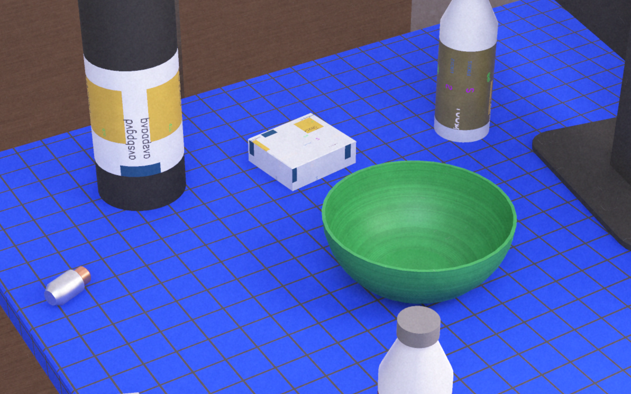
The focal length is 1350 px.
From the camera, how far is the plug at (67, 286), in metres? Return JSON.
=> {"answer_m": 1.184}
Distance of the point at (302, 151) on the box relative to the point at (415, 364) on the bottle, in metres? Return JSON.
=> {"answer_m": 0.461}
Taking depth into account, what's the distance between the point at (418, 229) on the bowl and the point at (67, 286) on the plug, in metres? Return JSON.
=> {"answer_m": 0.33}
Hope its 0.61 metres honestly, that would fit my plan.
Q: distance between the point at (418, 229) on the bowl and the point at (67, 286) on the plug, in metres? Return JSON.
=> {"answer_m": 0.33}
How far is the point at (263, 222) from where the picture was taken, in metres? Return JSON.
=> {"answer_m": 1.299}
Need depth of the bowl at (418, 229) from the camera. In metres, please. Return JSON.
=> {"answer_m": 1.267}
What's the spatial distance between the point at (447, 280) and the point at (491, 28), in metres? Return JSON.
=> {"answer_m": 0.336}
